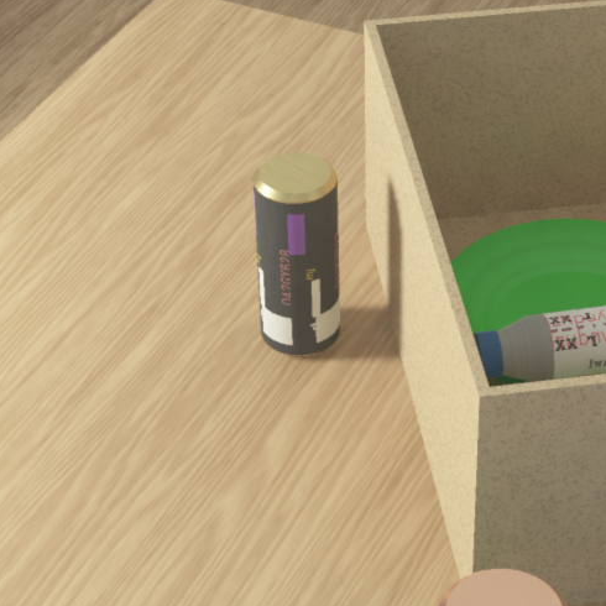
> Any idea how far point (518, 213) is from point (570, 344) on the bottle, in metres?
~0.211 metres
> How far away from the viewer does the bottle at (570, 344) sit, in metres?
~1.229 metres
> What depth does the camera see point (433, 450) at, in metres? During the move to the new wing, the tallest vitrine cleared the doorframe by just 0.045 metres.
~1.202 metres
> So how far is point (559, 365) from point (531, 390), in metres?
~0.215 metres
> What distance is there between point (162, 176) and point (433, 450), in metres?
~0.375 metres
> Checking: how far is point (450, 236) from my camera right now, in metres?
~1.399 metres
